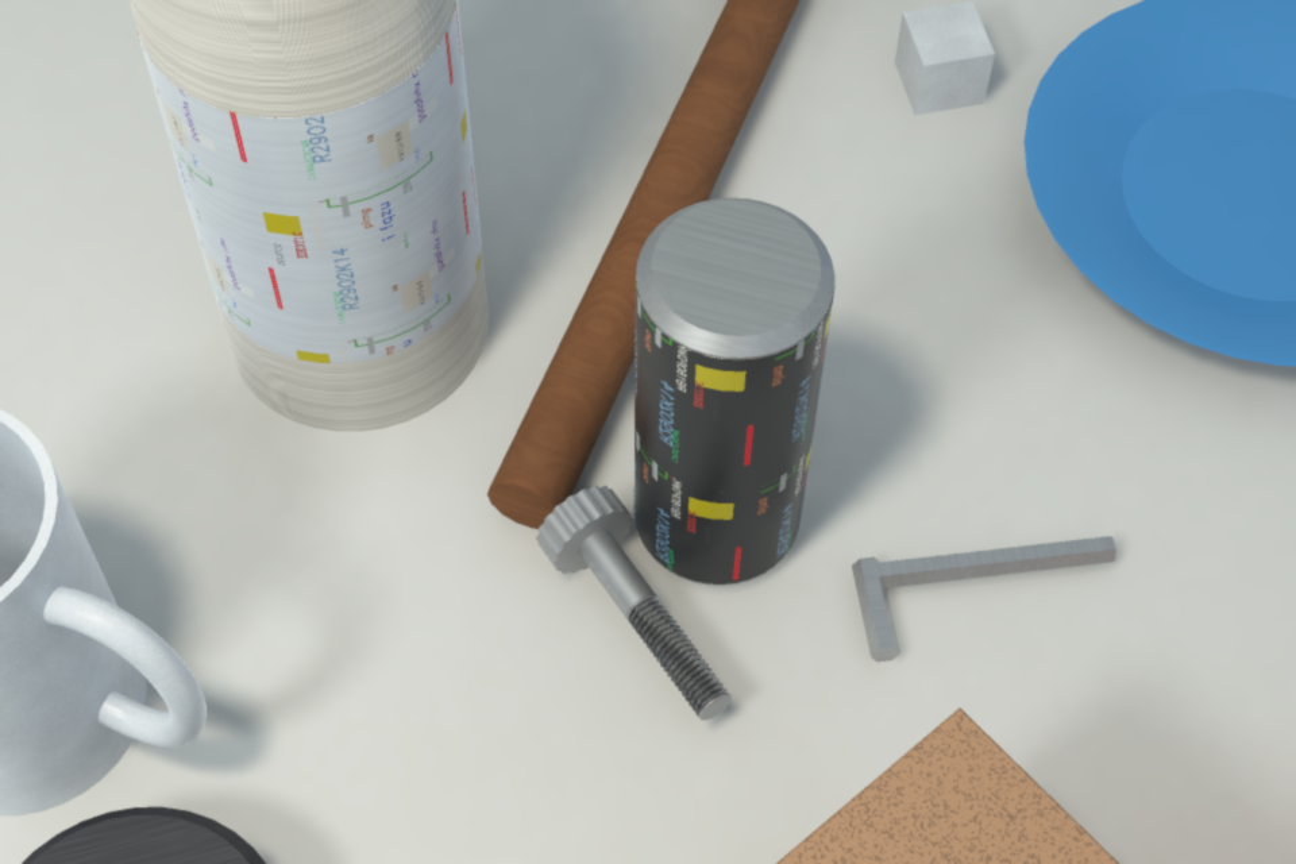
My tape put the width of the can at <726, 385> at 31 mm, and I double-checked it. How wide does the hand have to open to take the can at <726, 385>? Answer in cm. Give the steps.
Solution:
True size ≈ 3.1 cm (as stated)
No estimate is needed, so the answer is 3.1 cm.
